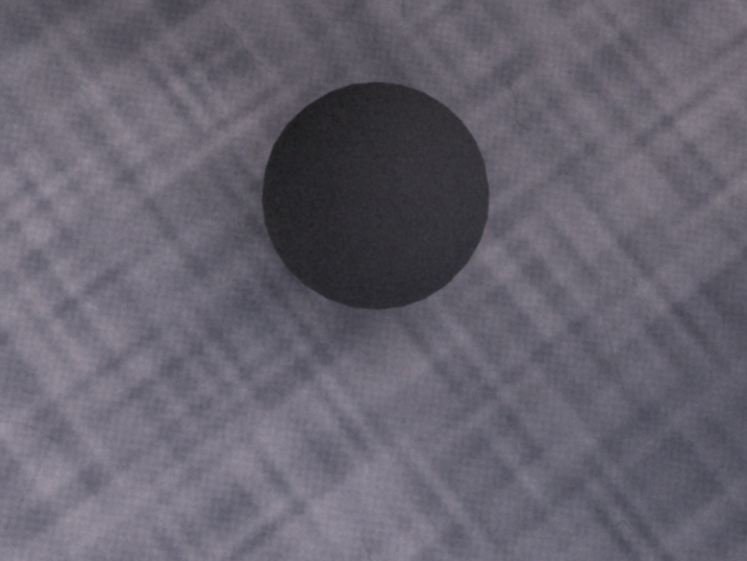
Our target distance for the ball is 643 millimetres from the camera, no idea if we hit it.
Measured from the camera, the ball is 253 millimetres away.
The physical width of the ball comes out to 41 millimetres.
